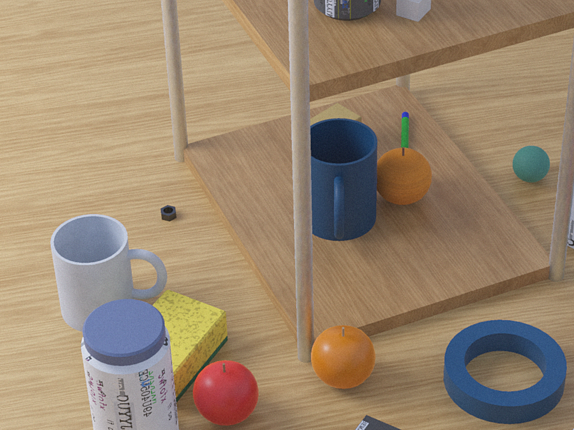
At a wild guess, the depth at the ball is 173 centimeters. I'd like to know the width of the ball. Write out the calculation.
Depth ≈ 171.5 cm
Opposite edges: (512, 163), (549, 163)
Size in the image = 549 - 512 = 37 px
Focal length ≈ 1600 px
Physical size = depth × size in the image / focal length = 171.5 × 37 / 1600 = 4.0 cm
